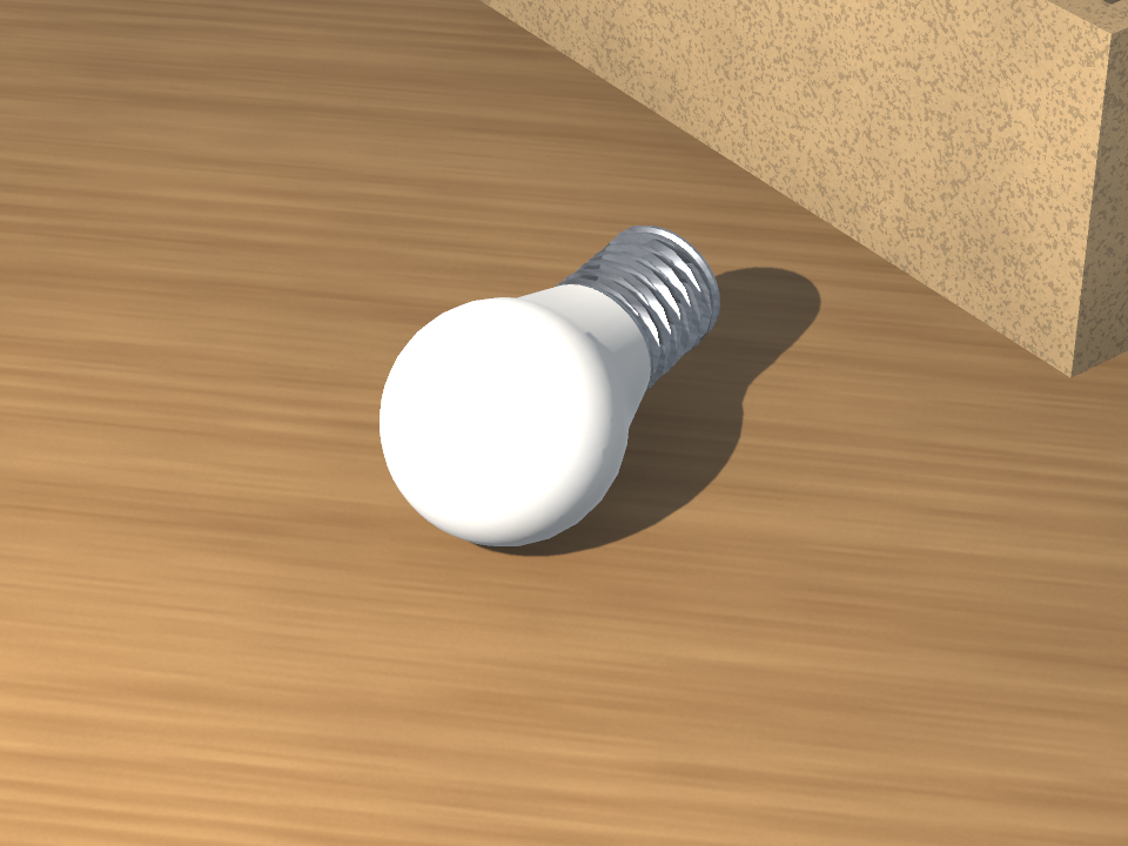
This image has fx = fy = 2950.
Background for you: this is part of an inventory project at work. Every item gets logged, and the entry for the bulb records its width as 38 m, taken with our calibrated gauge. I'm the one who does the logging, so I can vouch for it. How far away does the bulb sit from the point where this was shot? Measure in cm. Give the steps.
38 m can't be right, so I'll go by the picture.
True span ≈ 3.8 cm
Endpoints: (448, 310), (629, 427)
Apparent span = sqrt((629 - 448)^2 + (427 - 310)^2) = 216 px
Distance from the camera = focal length * true span / apparent span = 2950 * 3.8 / 216 = 51.9 cm
